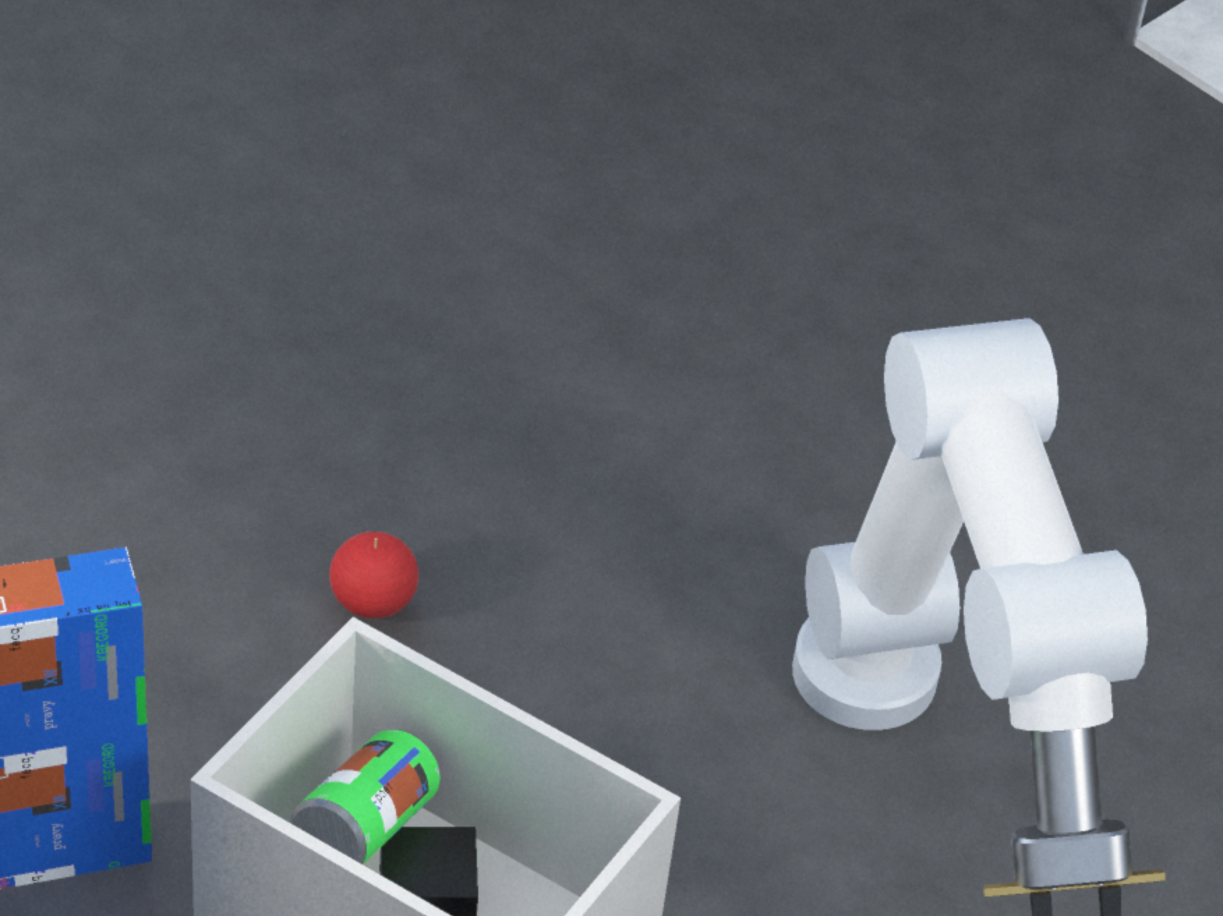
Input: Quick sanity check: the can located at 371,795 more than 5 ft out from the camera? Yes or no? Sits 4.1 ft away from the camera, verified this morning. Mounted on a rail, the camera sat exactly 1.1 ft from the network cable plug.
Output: No
